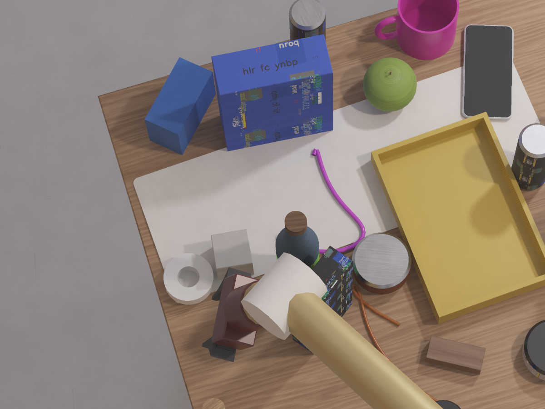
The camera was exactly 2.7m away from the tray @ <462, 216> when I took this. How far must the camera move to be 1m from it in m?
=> 1.7m.
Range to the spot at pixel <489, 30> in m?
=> Approx. 2.8m.
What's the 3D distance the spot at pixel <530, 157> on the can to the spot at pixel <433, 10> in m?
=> Approx. 0.3m.
